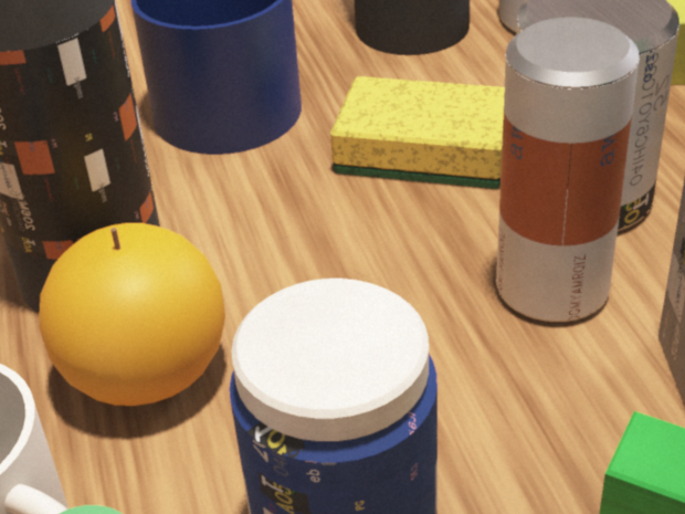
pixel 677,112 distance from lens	0.659 m
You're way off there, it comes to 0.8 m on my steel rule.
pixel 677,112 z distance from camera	0.8 m
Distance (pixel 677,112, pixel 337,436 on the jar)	0.462 m
